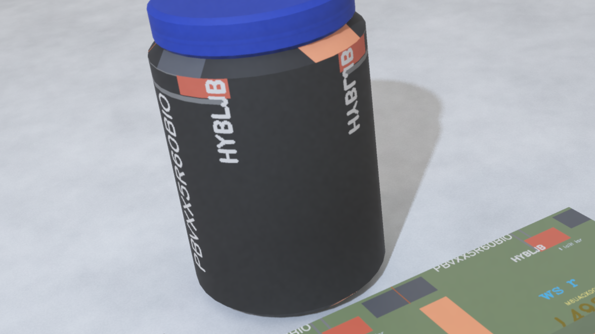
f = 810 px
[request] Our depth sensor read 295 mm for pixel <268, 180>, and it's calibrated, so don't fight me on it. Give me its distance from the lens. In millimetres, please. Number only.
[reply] 295
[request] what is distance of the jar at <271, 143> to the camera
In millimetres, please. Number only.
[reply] 288
